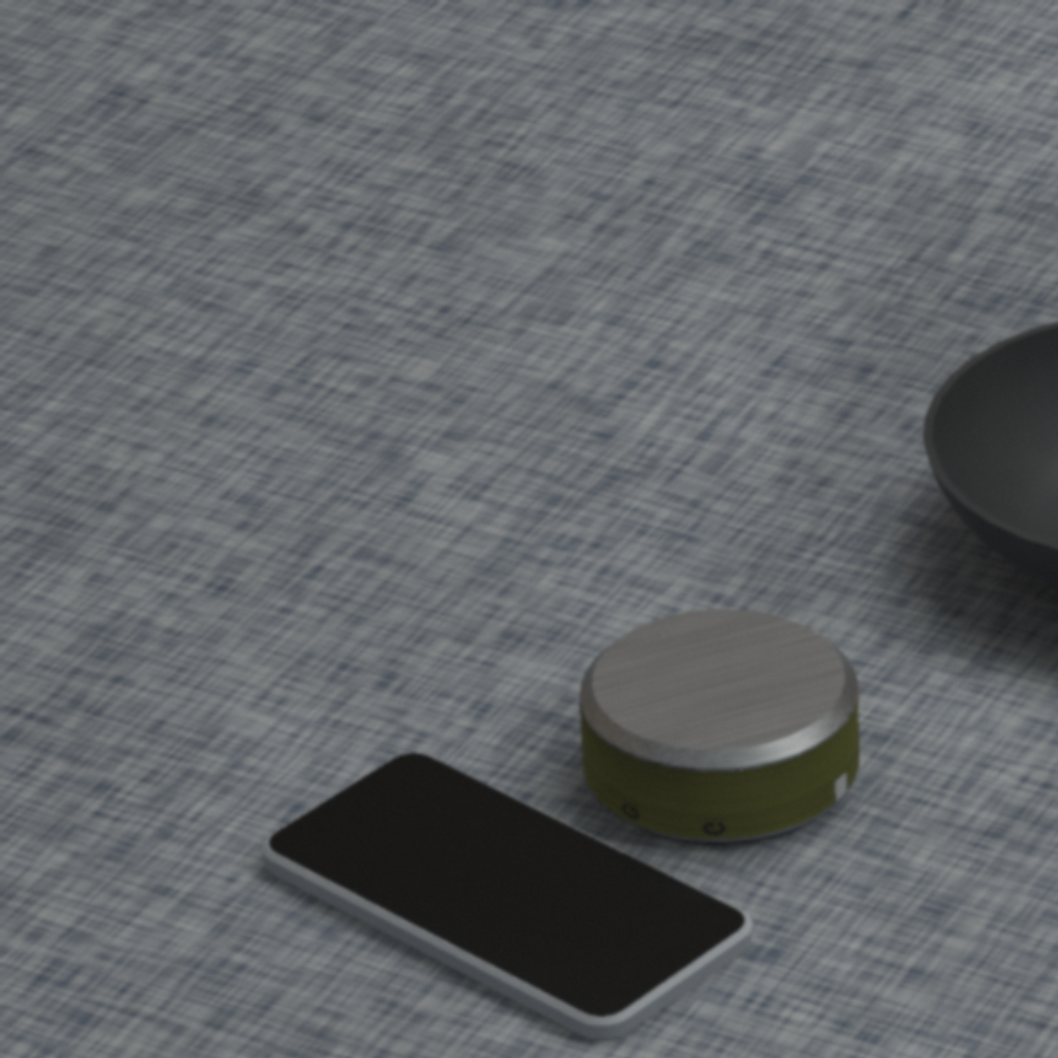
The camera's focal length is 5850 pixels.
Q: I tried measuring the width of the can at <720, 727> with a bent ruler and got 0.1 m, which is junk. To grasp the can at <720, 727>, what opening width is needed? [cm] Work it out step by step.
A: Distance from the camera ≈ 176.9 cm
Edge pixels: (582, 727), (858, 727)
Span in the image = 858 - 582 = 276 px
Physical span = distance from the camera · span in the image / focal length = 176.9 · 276 / 5850 = 8.3 cm
